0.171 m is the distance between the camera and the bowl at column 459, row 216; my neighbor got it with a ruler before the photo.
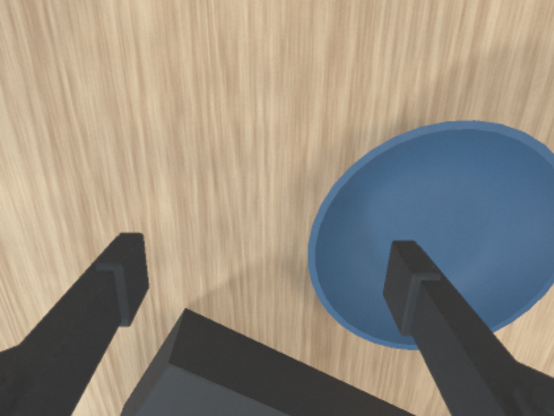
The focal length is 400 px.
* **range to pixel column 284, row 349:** 0.206 m.
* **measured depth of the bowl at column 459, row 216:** 0.171 m.
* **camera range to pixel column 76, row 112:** 0.154 m.
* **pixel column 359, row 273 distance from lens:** 0.18 m.
